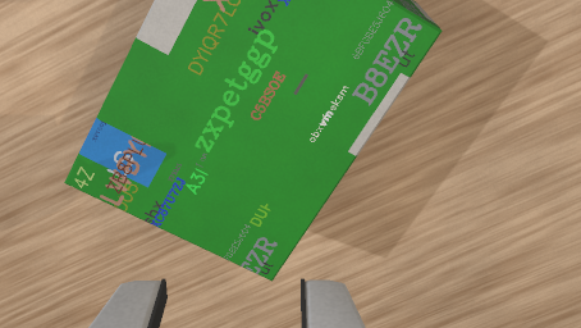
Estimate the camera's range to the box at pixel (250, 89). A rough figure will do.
roughly 20 cm
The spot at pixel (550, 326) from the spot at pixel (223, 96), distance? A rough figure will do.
roughly 20 cm
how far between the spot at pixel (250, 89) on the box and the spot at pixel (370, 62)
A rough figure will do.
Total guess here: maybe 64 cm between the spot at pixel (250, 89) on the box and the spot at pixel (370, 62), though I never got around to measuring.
roughly 4 cm
